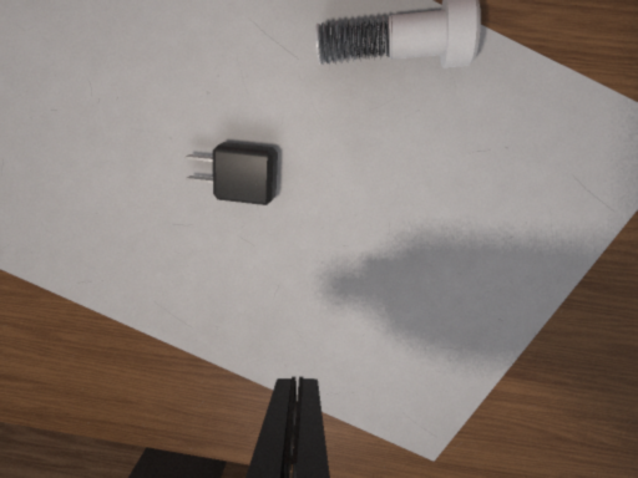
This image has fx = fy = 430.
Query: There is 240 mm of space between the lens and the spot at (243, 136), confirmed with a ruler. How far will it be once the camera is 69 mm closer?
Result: That comes to 171 mm.
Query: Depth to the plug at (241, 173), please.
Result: The camera depth at the plug at (241, 173) is 231 mm.
